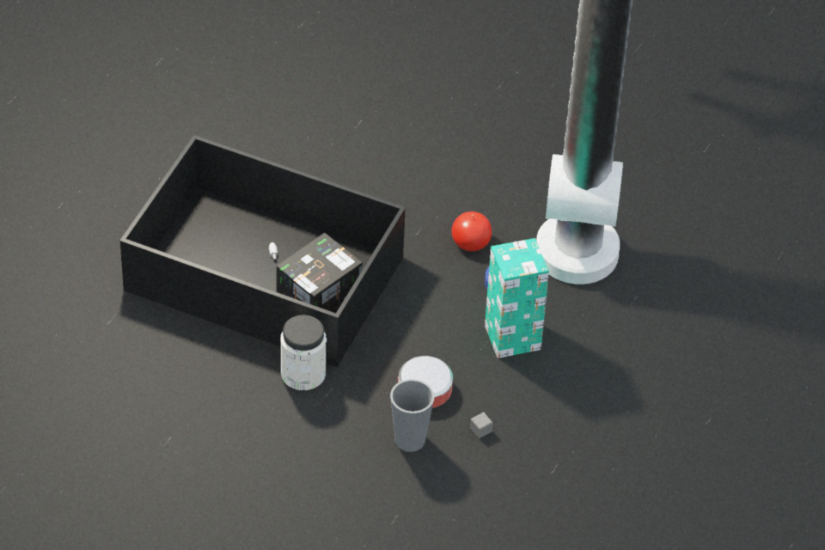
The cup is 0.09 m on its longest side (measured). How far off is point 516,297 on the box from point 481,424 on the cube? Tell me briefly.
Straight line: 0.16 m.
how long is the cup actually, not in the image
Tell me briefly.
No need to estimate: it's 0.09 m.
